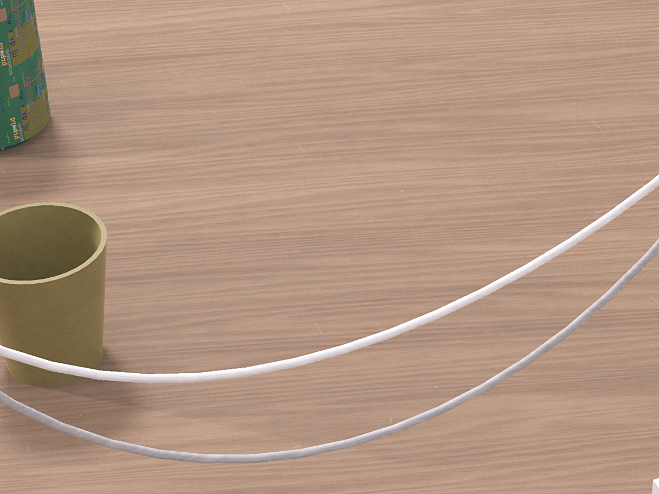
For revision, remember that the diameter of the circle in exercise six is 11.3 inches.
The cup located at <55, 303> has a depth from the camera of 40.5 inches.
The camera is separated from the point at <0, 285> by 40.1 inches.
